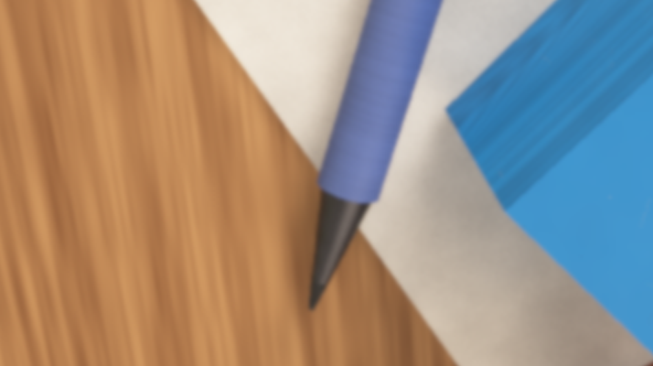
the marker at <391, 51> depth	8.7 in
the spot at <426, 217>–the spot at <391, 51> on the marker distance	2.1 in
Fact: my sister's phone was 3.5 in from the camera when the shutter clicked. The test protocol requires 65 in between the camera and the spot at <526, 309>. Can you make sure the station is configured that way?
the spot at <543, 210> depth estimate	6.5 in
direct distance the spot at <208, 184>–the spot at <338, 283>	1.8 in
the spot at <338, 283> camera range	10.2 in
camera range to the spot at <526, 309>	10.3 in
